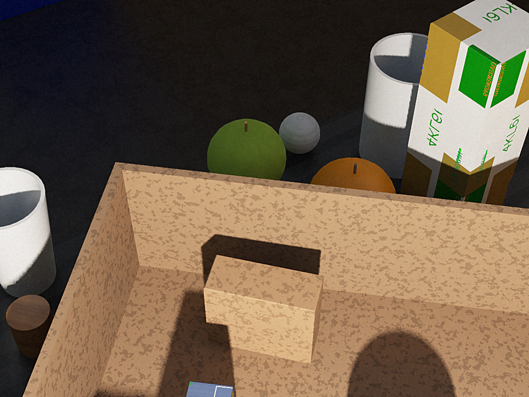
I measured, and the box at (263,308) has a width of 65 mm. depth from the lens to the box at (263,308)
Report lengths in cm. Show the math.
Actual span = 6.5 cm (from the question)
Edges: (204, 297), (319, 320)
Span in the image = √((319 − 204)² + (320 − 297)²) = 117 px
Focal length ≈ 800 px
Depth = focal length × actual span / span in the image = 800 × 6.5 / 117 = 44.4 cm
